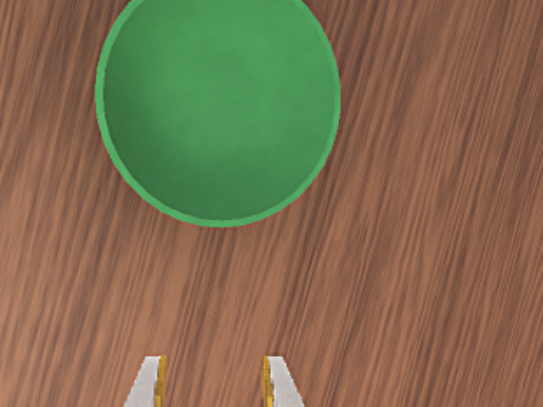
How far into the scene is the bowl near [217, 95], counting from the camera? 237 millimeters
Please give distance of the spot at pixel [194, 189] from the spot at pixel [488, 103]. 179 millimeters
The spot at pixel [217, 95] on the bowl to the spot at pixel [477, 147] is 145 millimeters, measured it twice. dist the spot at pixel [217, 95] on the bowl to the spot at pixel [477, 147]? 145 millimeters
